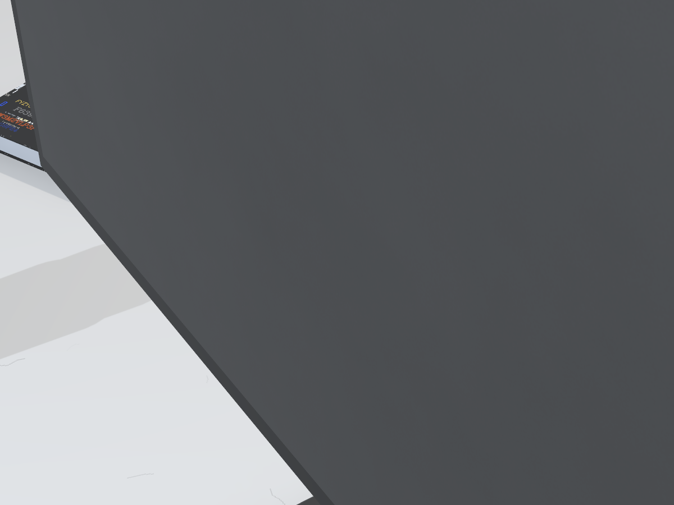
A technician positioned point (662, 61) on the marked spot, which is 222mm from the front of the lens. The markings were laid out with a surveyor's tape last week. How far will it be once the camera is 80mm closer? 142mm
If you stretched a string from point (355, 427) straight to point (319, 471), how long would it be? 49mm
